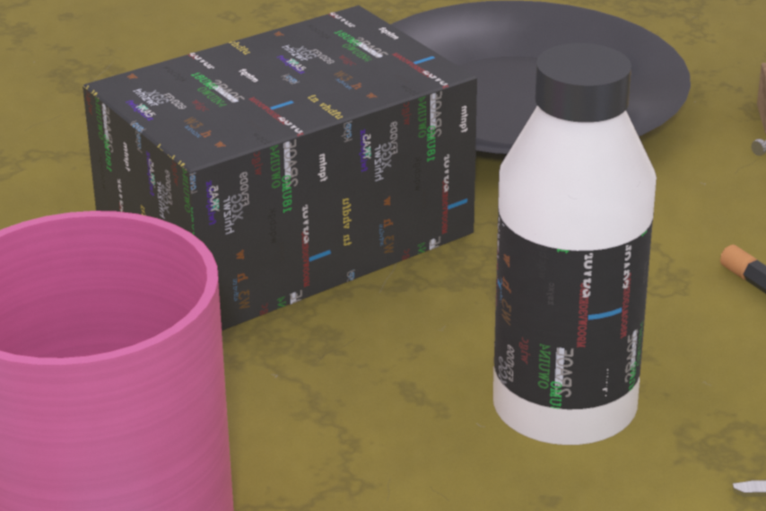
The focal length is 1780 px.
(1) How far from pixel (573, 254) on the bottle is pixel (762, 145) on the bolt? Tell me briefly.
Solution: roughly 0.235 meters
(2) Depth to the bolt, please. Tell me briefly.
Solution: The camera is 0.783 meters from the bolt.
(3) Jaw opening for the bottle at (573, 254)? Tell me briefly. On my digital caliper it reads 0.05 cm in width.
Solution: 0.05 cm can't be right. It looks like about 0.05 meters.
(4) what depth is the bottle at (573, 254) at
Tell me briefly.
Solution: Roughly 0.57 meters from the viewpoint.
